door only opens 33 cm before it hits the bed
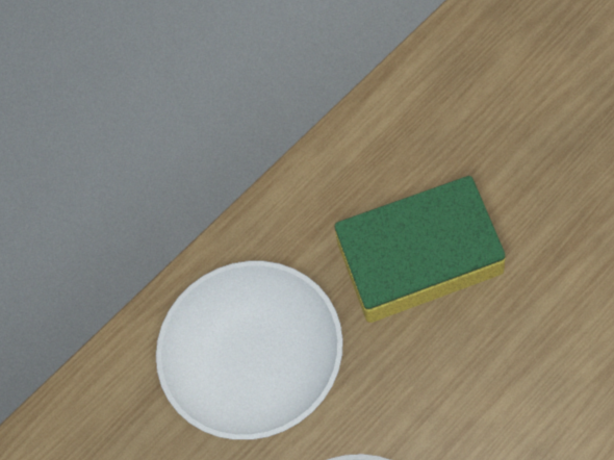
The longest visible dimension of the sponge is 10 cm.
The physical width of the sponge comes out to 7 cm.
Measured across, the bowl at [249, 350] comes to 11 cm.
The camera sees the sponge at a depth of 99 cm.
